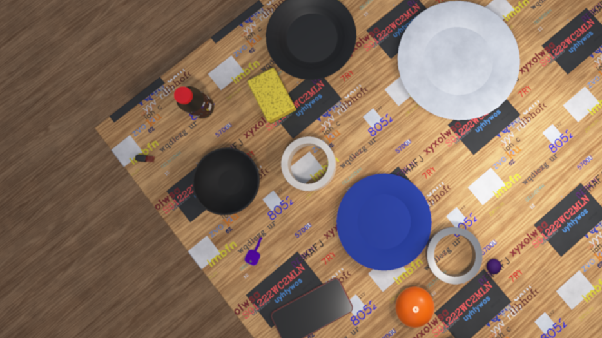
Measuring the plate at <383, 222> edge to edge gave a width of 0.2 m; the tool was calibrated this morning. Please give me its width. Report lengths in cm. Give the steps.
Physical size = 20.0 cm (as stated)
No estimate is needed, so the answer is 20.0 cm.
